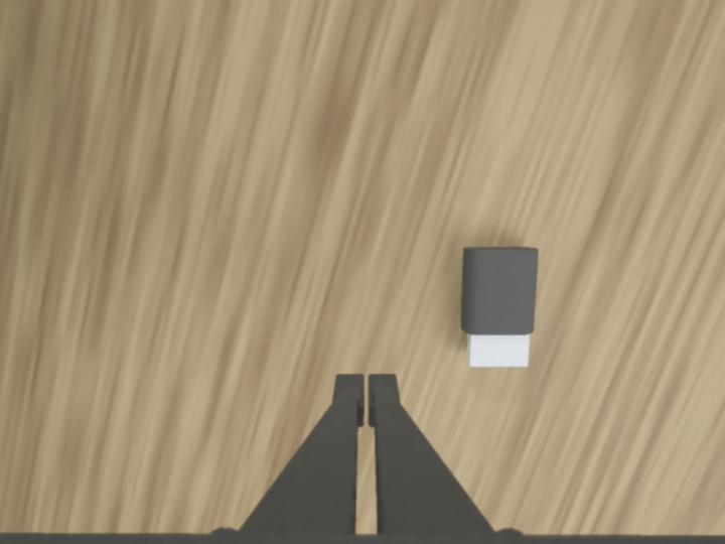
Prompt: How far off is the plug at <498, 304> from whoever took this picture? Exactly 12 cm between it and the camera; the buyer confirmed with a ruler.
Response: 12 cm

